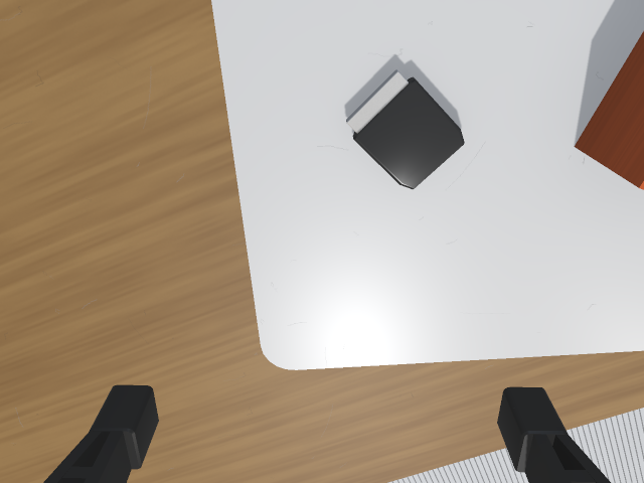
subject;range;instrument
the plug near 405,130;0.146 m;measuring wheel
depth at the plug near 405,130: 0.146 m
